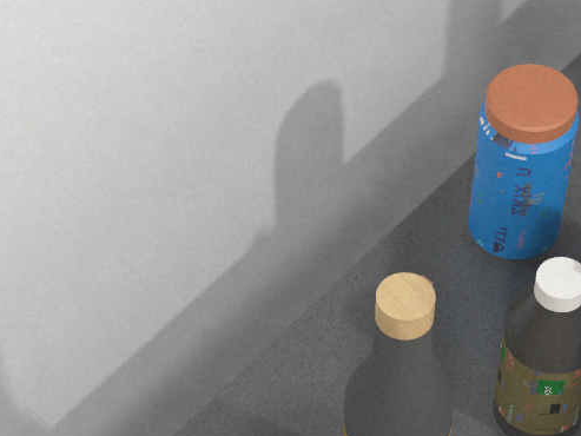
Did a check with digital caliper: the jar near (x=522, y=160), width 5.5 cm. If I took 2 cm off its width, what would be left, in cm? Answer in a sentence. That would be 3.5 cm.
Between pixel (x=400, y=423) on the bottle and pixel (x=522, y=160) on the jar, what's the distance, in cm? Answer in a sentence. It comes to 22.1 cm.
